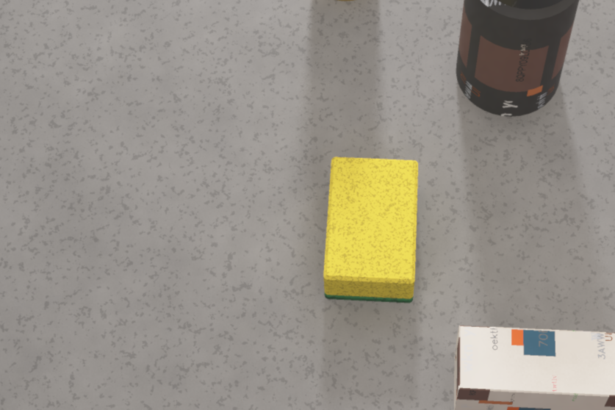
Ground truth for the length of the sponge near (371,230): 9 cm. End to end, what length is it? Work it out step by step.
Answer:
Real span ≈ 9.0 cm (as stated)
No estimate is needed, so the answer is 9.0 cm.
